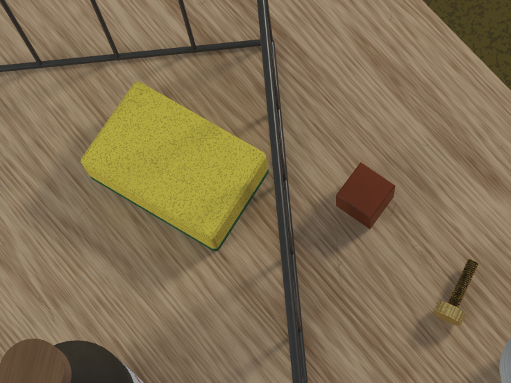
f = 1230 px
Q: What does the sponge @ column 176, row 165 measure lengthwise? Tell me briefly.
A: It's about 10.8 centimeters long.
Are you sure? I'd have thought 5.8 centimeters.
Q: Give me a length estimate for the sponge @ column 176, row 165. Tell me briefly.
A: My estimate is 10.8 centimeters.
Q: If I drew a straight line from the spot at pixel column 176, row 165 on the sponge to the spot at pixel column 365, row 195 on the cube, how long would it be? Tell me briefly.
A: The distance is about 12.5 centimeters.
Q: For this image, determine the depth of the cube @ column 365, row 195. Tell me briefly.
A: Somewhere near 79.8 centimeters.
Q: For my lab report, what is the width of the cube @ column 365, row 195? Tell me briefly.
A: It's about 3 centimeters across.
